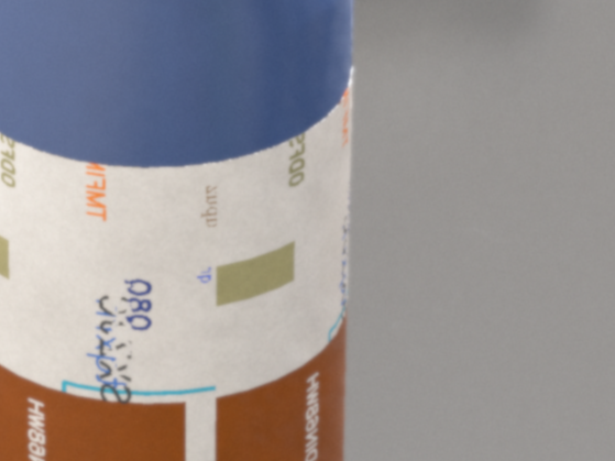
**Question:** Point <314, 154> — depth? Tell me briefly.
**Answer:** Around 64.8 cm.

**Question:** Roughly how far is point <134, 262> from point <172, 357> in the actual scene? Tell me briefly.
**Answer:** Looks like 1.6 cm.

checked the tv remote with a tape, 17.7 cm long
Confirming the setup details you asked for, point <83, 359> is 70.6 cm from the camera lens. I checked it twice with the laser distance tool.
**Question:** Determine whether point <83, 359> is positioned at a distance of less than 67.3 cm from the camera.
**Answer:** no

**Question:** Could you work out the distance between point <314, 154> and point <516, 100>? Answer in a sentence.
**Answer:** I get 22.4 cm.

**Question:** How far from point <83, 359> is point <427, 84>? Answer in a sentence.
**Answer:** It comes to 23.1 cm.

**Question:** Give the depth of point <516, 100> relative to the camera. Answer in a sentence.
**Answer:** That's 92.1 cm.

